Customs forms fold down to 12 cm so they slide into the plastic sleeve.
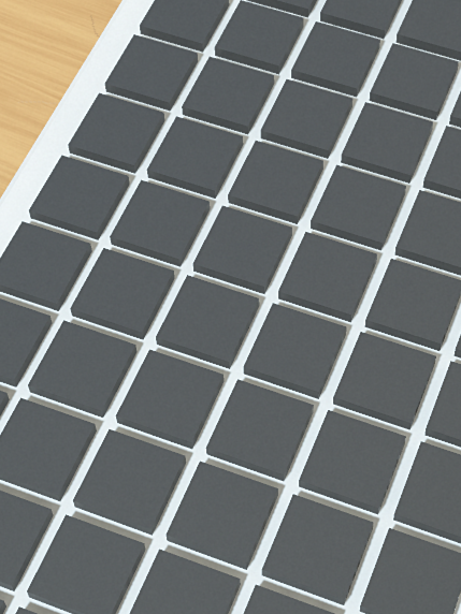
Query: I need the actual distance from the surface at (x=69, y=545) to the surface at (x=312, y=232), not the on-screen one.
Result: ~8.5 cm.
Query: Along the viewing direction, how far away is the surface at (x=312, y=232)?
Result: ~30.7 cm.
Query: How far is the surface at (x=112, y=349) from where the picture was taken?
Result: ~29 cm.
